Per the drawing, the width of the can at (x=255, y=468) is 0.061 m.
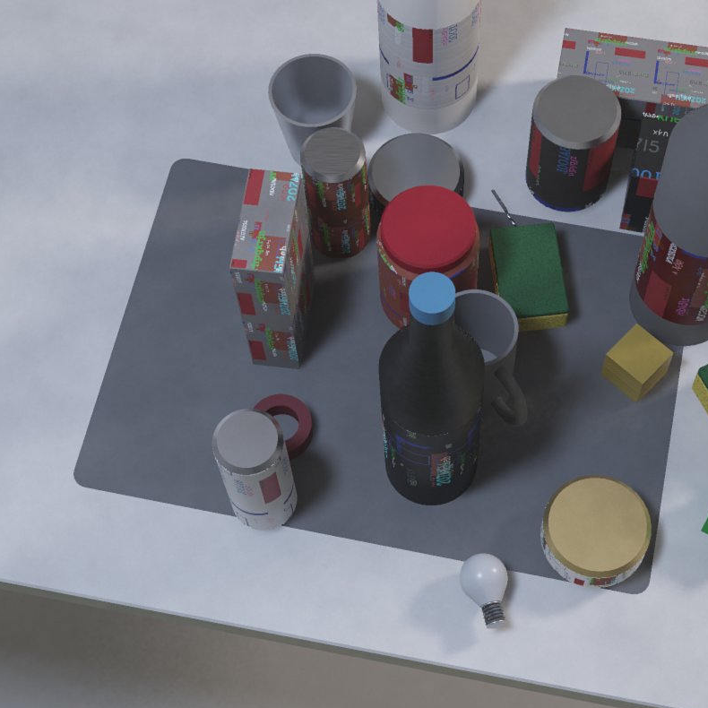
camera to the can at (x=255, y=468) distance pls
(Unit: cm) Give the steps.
Real size = 6.1 cm (your figure)
Opposite edges: (223, 480), (288, 458)
Size in the image = sqrt((288 - 223)^2 + (480 - 458)^2) = 69 px
Focal length: about 1510 px
Depth = focal length * real size / size in the image = 1510 * 6.1 / 69 = 133.5 cm
